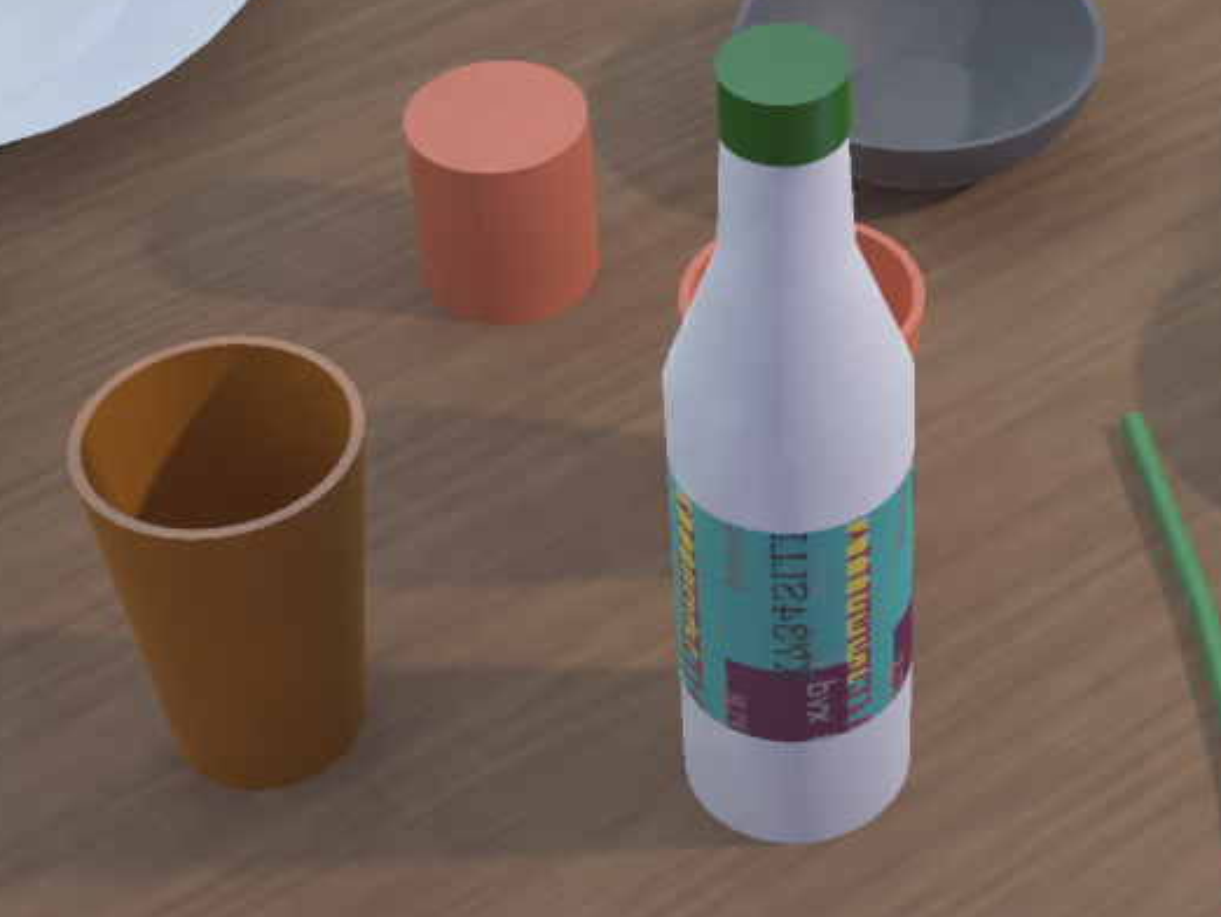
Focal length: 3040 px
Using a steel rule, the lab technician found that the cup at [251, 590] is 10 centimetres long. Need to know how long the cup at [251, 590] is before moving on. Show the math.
Actual span ≈ 10.0 cm (from the question)
So the length is 10.0 cm.
